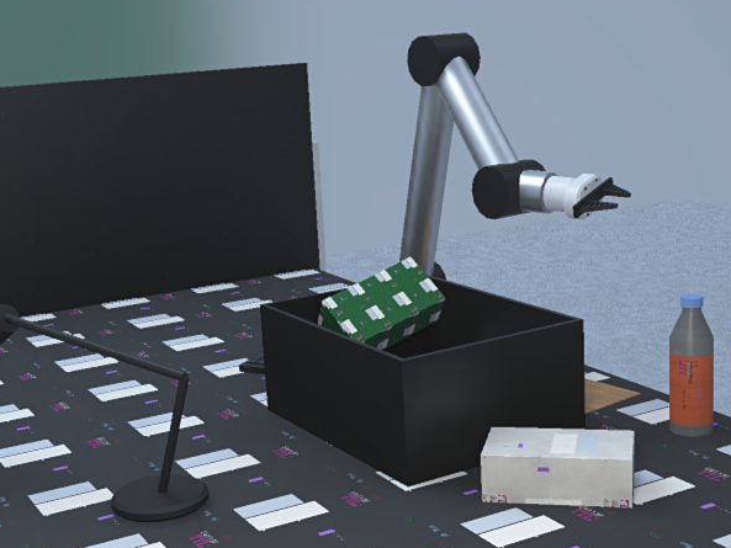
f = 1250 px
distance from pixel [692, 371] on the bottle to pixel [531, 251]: 4.92 metres
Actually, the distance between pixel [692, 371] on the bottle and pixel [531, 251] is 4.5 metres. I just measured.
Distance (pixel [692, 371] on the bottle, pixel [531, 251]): 4.5 metres
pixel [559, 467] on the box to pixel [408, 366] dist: 0.21 metres
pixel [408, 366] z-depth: 1.45 metres
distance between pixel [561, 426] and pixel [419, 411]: 0.22 metres
